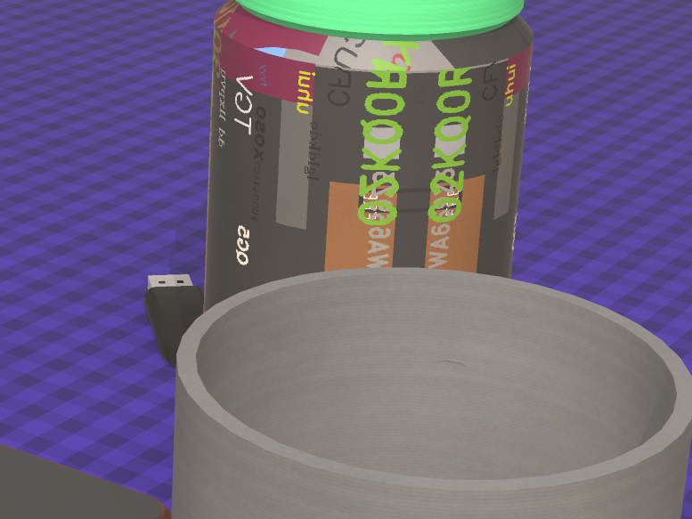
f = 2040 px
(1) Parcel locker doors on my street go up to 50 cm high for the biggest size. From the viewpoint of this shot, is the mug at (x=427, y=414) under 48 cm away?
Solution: Yes
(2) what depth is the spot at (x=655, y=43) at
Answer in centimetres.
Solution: 87 cm
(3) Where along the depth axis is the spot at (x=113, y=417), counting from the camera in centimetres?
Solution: 52 cm
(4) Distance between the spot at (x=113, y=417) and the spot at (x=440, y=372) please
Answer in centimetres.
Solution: 18 cm
